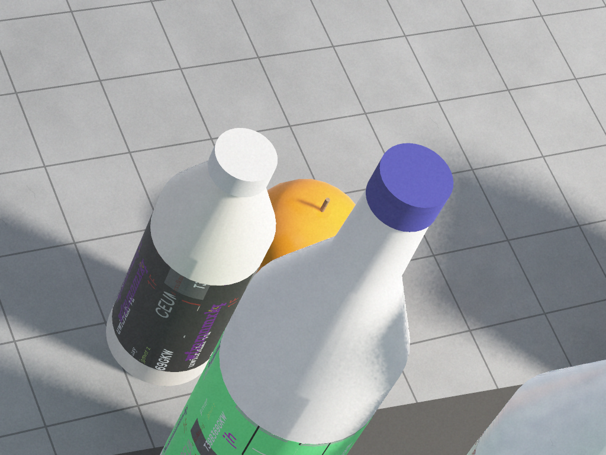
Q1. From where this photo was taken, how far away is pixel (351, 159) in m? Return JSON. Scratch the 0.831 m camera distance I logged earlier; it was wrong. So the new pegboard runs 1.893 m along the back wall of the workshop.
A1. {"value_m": 1.151}

